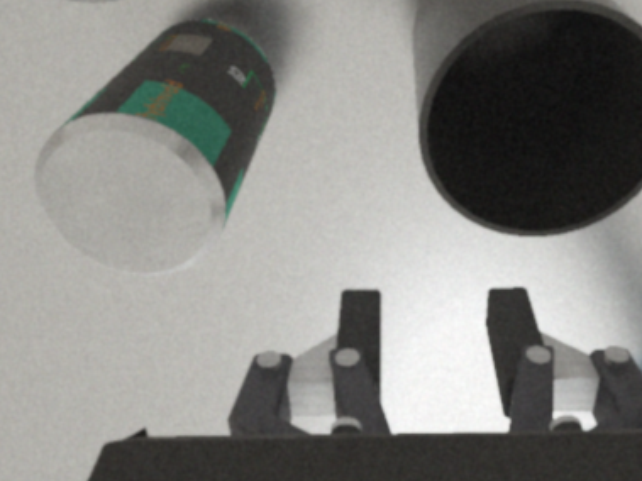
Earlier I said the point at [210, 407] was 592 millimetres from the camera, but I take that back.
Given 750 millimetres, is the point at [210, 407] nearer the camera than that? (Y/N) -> Y
